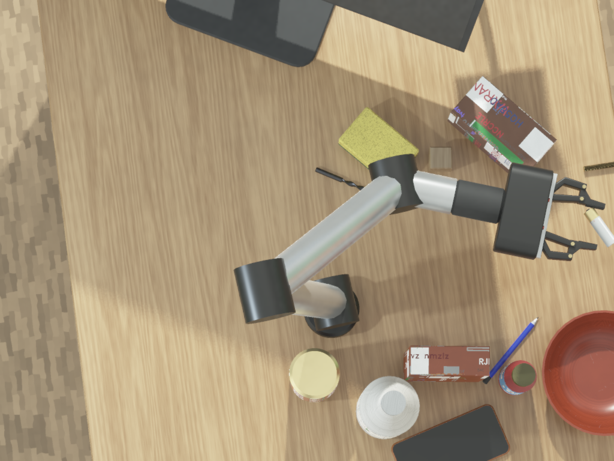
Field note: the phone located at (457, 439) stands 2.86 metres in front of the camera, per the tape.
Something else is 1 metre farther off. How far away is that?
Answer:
3.86 metres.
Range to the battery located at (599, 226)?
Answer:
~2.55 metres.
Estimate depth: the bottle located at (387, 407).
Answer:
~2.57 metres.
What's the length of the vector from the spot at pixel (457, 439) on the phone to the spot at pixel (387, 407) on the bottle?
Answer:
~0.31 metres.
